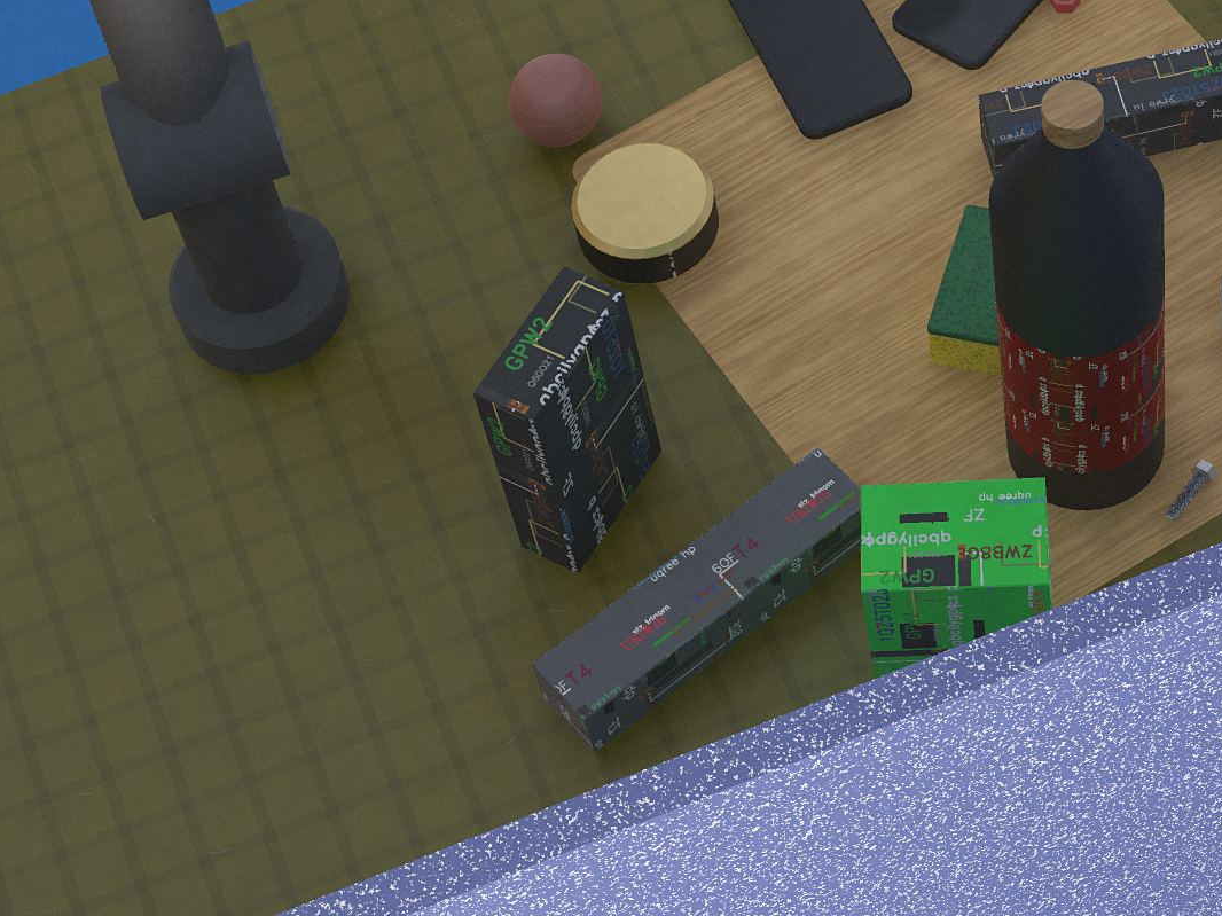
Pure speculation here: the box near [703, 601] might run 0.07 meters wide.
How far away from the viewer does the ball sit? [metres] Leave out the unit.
2.02
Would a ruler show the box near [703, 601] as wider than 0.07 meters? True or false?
false
